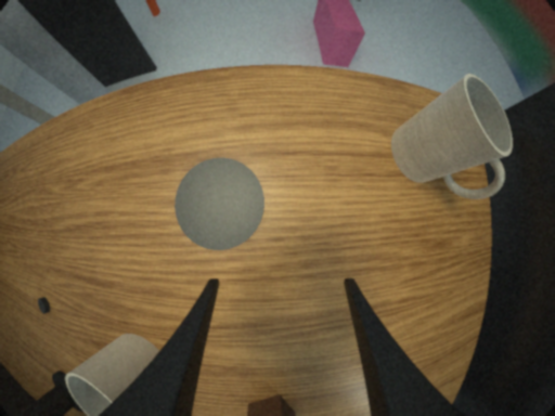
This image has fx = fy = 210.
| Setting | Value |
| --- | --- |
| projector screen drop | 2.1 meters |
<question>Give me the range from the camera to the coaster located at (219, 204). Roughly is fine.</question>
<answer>0.19 meters</answer>
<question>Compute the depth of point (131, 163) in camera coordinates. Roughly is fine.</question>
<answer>0.19 meters</answer>
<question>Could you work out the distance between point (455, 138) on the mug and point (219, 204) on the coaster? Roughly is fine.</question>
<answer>0.21 meters</answer>
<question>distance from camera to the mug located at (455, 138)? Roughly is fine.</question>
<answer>0.11 meters</answer>
